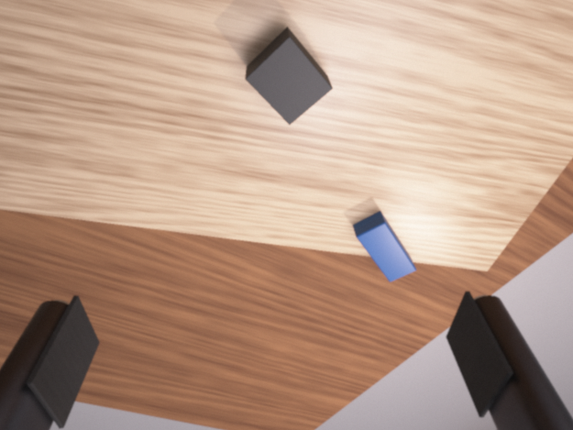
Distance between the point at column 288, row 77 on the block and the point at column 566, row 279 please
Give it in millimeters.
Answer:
1654
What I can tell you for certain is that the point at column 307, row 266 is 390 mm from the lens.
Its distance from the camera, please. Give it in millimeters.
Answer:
390
